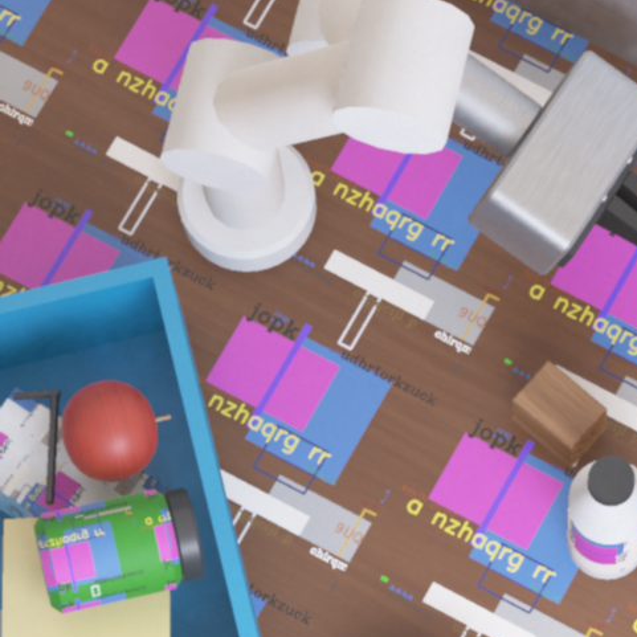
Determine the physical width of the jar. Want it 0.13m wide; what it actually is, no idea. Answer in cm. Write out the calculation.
Distance from the camera ≈ 244.7 cm
Edges: (109, 500), (130, 597)
Size in the image = sqrt((130 - 109)^2 + (597 - 500)^2) = 99 px
Focal length ≈ 3870 px
Actual size = distance from the camera * size in the image / focal length = 244.7 * 99 / 3870 = 6.3 cm
